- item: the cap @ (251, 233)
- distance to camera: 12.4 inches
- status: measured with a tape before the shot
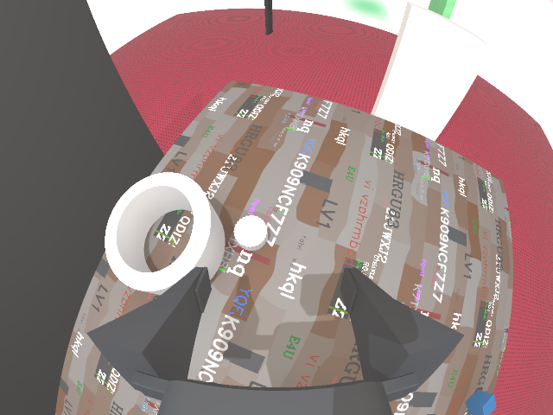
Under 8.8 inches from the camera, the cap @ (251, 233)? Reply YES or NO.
NO
